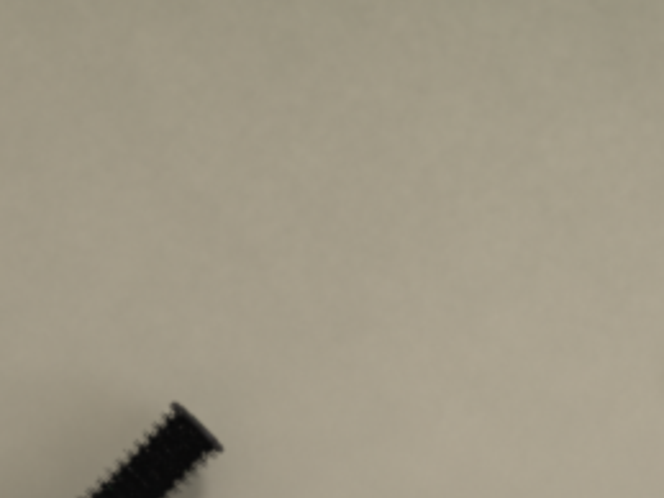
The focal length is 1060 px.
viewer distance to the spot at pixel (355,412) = 0.249 metres
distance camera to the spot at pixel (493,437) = 0.247 metres
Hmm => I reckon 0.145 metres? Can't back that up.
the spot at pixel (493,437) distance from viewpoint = 0.247 metres
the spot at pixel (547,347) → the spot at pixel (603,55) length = 0.086 metres
